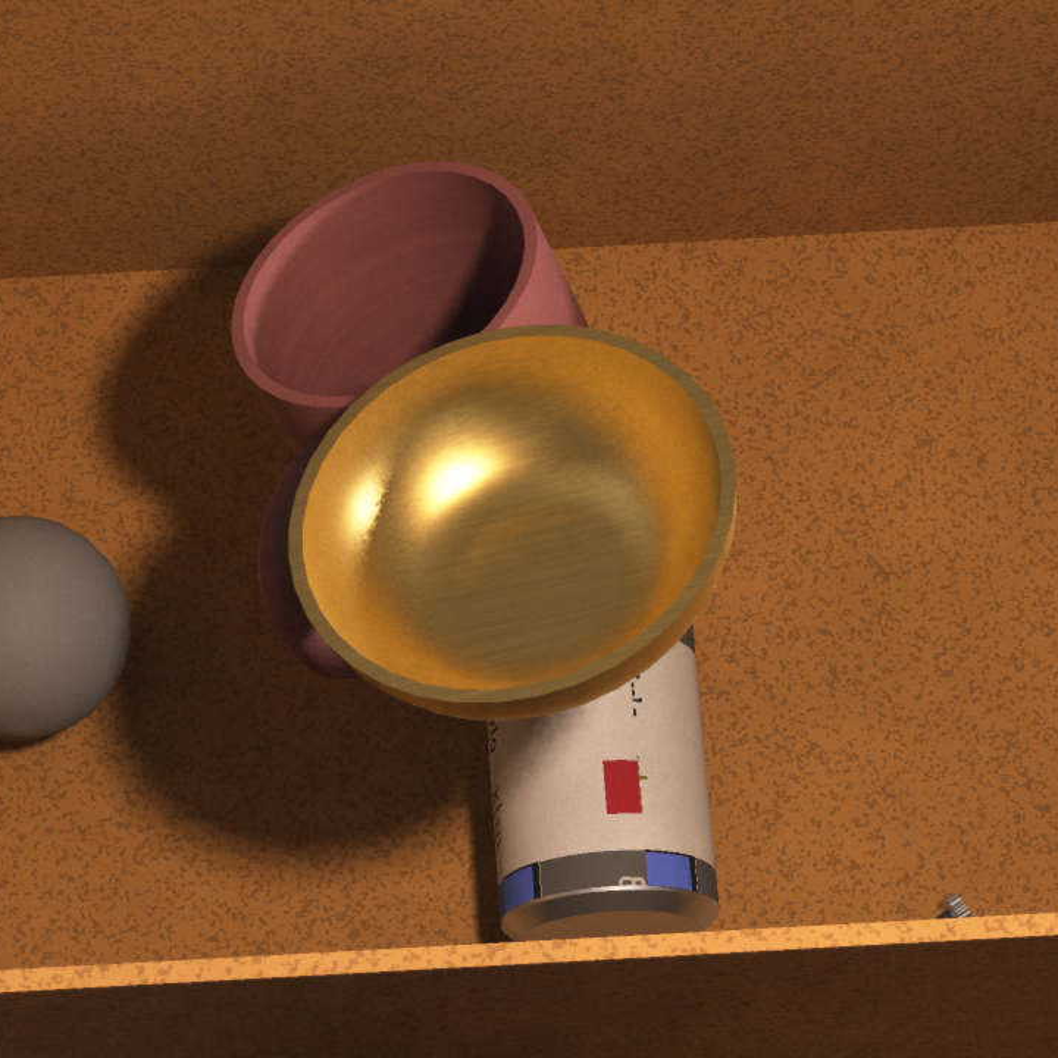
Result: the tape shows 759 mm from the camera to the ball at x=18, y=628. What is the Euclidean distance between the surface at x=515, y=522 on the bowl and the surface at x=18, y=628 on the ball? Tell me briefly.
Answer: Straight line: 151 mm.
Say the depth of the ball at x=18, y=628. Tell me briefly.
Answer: You said it's 759 mm.
